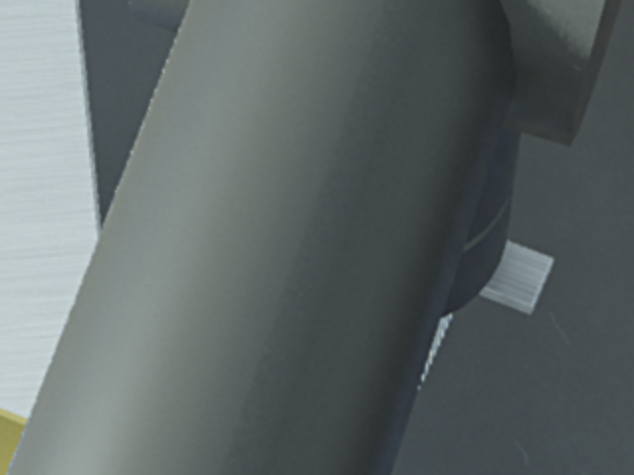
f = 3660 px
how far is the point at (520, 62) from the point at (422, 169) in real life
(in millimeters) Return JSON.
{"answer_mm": 53}

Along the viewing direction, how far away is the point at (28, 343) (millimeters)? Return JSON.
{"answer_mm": 1528}

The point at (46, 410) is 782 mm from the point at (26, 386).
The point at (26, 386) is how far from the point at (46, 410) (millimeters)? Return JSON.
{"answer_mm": 782}

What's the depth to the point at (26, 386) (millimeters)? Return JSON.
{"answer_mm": 1519}

